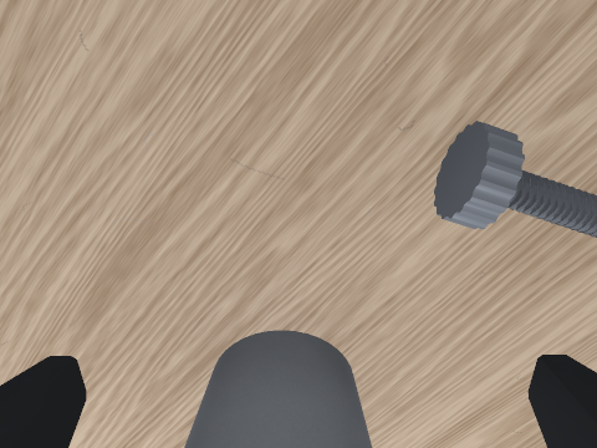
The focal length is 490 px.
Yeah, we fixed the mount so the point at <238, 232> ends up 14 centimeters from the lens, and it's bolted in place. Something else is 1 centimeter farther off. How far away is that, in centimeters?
That would be 15 centimeters.
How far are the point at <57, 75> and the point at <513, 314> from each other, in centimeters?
I get 14.5 centimeters.
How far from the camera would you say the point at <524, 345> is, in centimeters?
That's 16 centimeters.
